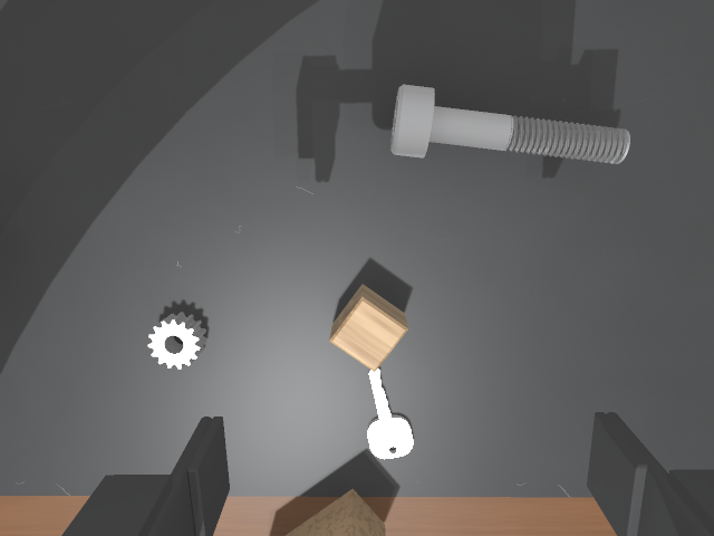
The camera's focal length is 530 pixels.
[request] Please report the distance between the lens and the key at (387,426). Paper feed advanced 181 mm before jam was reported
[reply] 282 mm
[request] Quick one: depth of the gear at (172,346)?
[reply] 270 mm
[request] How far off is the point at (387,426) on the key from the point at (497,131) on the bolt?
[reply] 159 mm
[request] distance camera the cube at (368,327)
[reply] 246 mm
